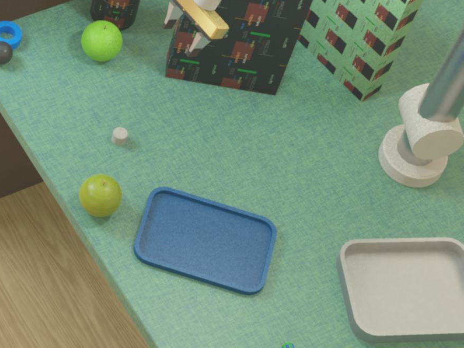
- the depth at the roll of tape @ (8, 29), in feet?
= 10.1
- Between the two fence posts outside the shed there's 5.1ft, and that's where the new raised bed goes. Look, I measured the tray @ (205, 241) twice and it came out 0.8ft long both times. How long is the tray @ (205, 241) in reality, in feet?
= 0.8
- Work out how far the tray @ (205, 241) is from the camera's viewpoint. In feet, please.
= 9.9
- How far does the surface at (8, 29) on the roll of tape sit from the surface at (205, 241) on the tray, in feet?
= 1.9
